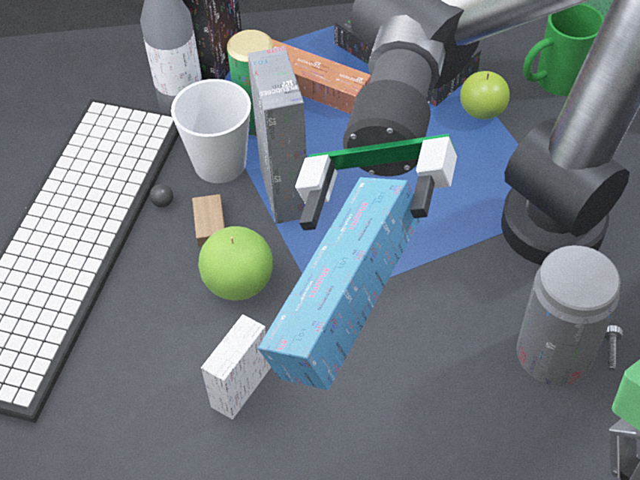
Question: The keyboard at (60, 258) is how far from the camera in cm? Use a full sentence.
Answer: The distance between the lens and the keyboard at (60, 258) is 108.5 centimetres.

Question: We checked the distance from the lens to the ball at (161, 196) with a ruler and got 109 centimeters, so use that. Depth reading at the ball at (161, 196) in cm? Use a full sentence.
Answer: Along the camera's viewing axis, the ball at (161, 196) is 109 centimetres out.

